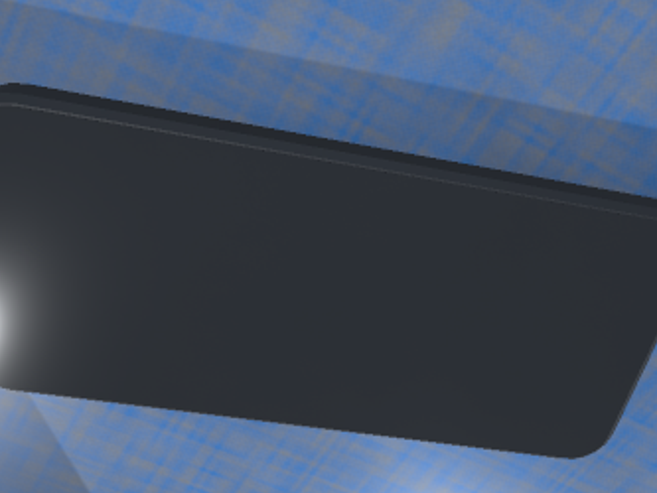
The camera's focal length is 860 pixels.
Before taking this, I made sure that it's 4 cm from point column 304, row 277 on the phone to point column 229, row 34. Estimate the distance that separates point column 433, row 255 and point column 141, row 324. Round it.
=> Straight line: 5 cm.
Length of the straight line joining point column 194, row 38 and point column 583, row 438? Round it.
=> Straight line: 10 cm.
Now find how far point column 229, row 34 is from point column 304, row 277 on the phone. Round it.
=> It comes to 4 cm.
